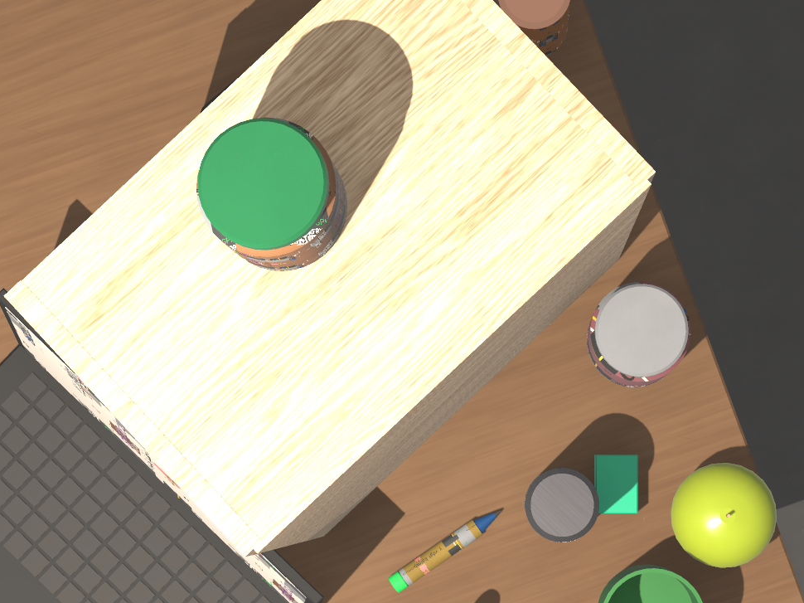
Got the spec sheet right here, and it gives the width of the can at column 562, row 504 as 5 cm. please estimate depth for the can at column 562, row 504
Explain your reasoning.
Actual size = 5.0 cm (from the question)
Edges: (525, 505), (598, 505)
Apparent size = 598 - 525 = 73 px
Focal length ~ 2460 px
Depth = focal length * actual size / apparent size = 2460 * 5.0 / 73 = 168.5 cm
